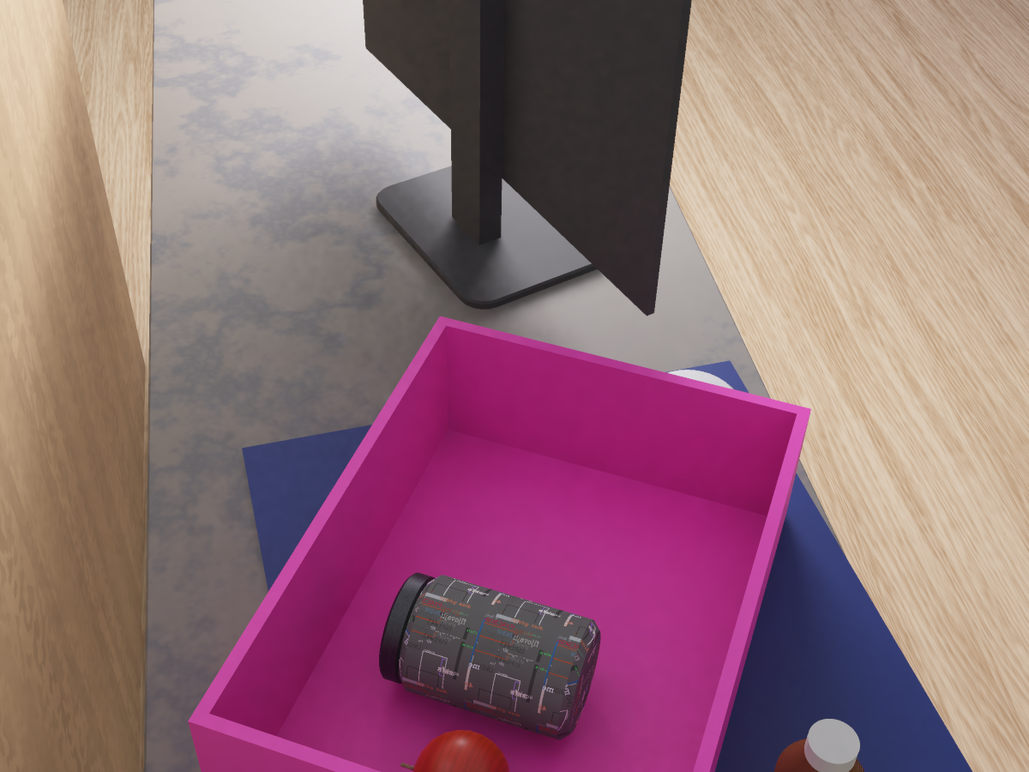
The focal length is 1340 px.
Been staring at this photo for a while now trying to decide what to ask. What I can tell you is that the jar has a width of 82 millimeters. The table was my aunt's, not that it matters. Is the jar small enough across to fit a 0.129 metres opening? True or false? true
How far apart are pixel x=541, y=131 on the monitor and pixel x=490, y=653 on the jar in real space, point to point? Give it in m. 0.511 metres
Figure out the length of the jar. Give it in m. 0.146 metres end to end.
